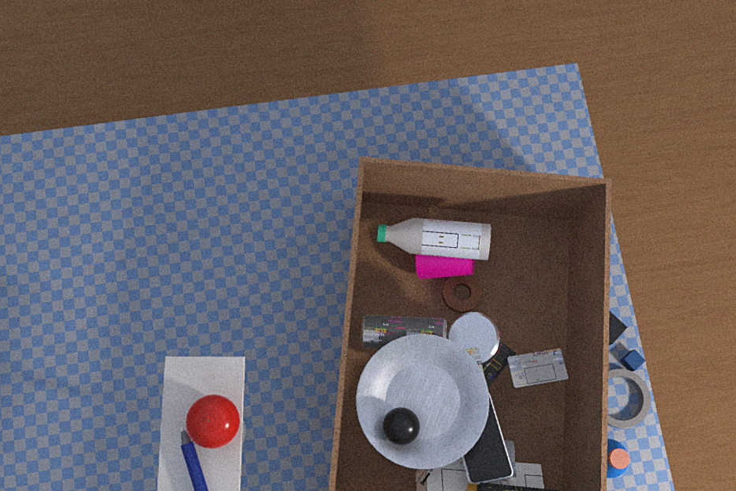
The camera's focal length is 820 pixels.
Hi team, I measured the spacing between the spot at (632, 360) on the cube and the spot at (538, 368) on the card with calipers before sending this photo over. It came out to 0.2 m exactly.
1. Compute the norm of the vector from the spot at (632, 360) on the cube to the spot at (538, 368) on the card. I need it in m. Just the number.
0.2
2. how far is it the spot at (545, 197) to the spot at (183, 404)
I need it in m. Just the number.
0.6
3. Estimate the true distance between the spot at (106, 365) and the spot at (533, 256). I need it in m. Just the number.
0.7
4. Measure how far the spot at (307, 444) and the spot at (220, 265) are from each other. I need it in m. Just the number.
0.3
